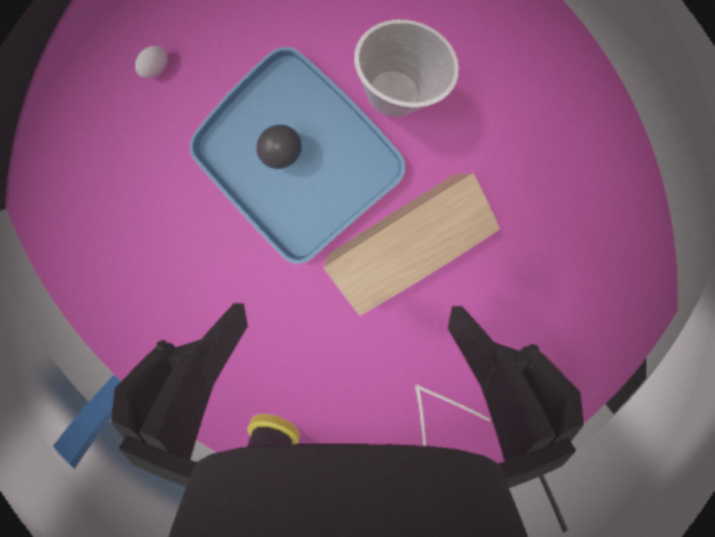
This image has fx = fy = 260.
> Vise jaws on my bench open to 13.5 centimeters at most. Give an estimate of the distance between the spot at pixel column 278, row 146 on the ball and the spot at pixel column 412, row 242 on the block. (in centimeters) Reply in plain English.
Looks like 14.3 cm.
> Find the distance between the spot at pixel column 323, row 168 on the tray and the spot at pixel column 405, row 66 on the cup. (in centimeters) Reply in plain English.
Straight line: 13.1 cm.
